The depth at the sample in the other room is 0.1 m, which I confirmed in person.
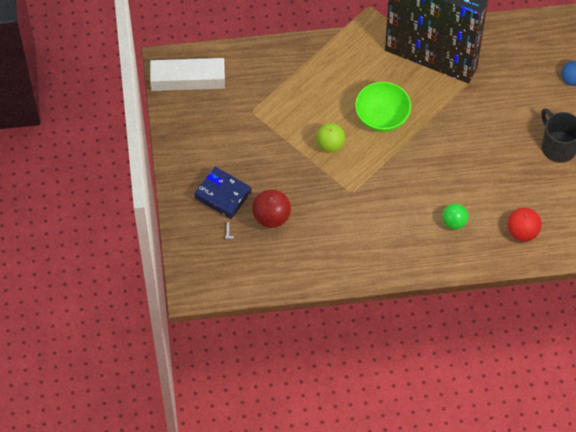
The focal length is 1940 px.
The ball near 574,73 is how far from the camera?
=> 4.35 m
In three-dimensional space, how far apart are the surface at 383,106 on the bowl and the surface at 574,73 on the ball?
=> 0.43 m
